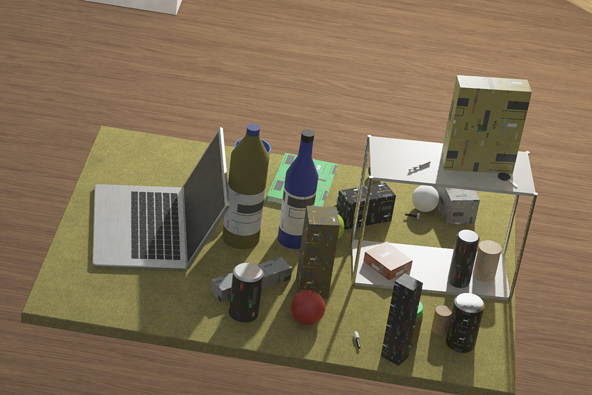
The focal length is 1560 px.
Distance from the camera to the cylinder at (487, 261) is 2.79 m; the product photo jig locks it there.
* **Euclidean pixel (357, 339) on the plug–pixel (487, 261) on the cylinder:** 0.31 m
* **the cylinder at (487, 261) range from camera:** 2.79 m
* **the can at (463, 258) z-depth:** 2.75 m
